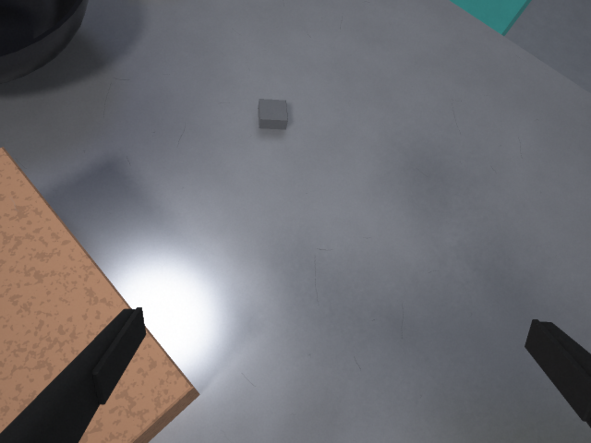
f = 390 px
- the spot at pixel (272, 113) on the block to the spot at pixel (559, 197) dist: 8.7 in.
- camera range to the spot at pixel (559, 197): 11.5 in.
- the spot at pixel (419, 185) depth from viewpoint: 10.8 in.
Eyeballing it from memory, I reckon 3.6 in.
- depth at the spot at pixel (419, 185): 10.8 in.
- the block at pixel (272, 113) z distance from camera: 10.5 in.
